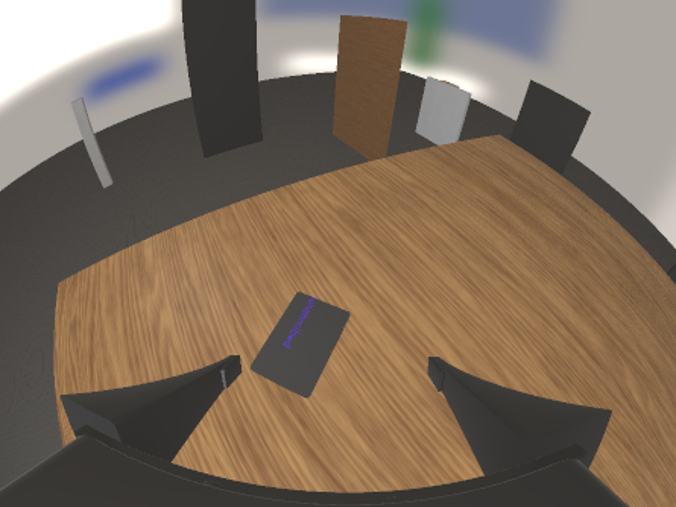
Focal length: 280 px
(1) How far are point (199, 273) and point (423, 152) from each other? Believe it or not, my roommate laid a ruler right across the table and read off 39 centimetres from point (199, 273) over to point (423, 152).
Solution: 39 centimetres
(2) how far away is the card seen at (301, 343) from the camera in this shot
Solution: 21 centimetres
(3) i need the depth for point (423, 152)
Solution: 44 centimetres
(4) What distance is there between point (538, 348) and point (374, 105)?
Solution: 180 centimetres
